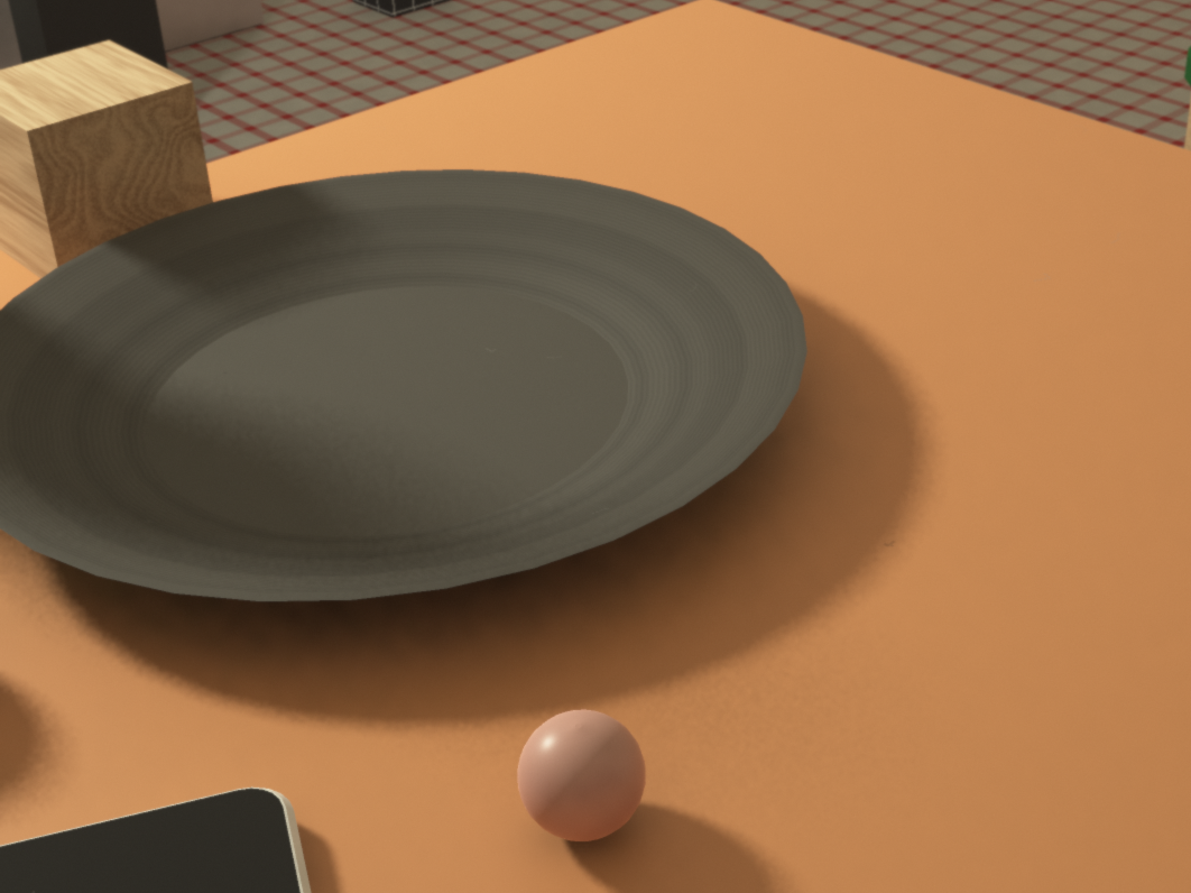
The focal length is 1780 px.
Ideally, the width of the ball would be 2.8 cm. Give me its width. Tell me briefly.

About 2.5 cm across.

